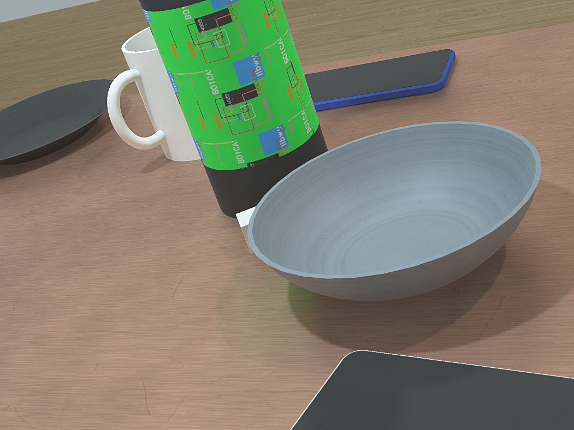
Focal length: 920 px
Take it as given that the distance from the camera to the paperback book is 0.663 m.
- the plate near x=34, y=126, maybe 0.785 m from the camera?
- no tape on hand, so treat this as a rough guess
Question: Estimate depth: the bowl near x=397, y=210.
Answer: approximately 0.576 m

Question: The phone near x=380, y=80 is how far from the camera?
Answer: approximately 0.774 m

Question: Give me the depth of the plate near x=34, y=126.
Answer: approximately 0.98 m

